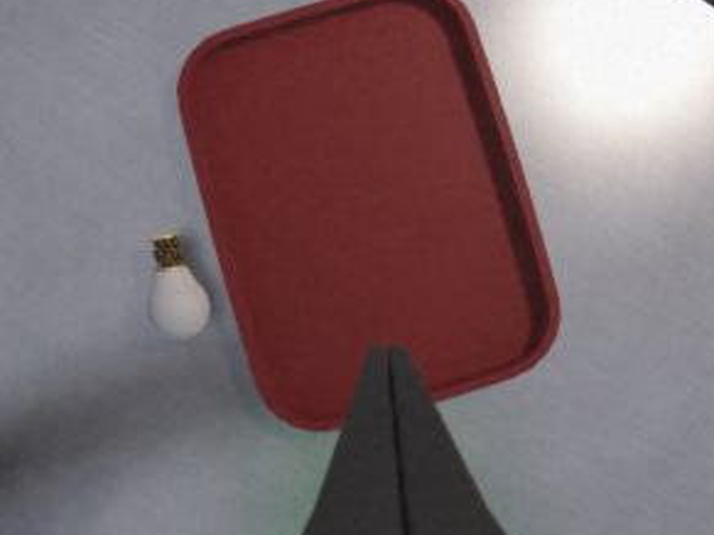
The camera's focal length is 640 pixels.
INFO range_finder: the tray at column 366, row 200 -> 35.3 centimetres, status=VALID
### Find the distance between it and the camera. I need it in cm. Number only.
35.3

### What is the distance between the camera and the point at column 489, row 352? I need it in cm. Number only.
36

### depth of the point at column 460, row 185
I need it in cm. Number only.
35.2

